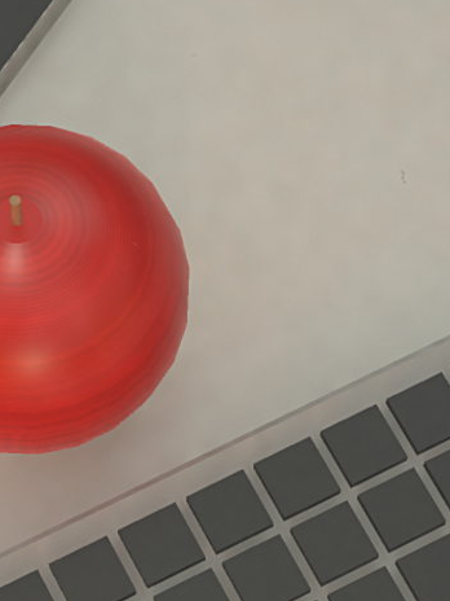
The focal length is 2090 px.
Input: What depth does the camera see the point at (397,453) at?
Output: 52.3 cm.
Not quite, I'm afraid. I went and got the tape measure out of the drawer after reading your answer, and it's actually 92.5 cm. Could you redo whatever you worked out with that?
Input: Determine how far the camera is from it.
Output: 92.5 cm.
